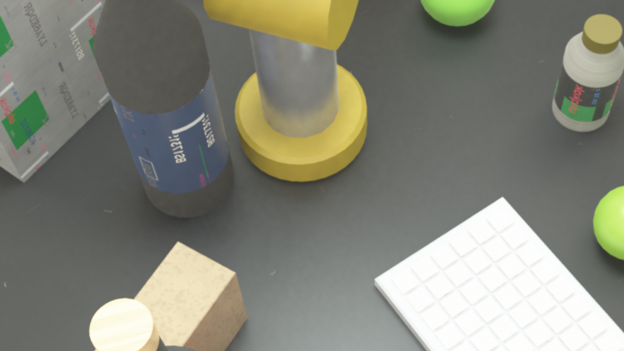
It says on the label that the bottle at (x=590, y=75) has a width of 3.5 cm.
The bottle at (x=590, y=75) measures 3.5 cm across.
